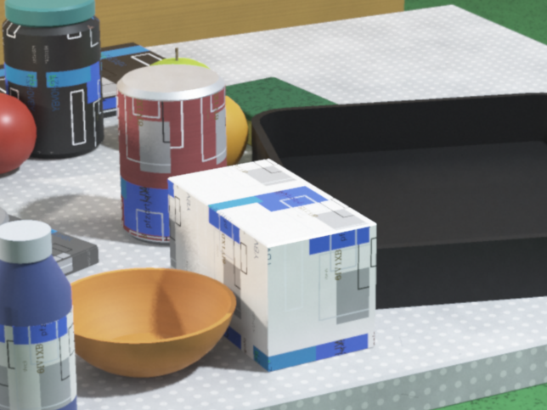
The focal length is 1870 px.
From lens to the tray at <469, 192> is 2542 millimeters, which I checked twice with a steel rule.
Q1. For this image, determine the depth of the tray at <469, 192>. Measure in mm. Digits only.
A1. 2542

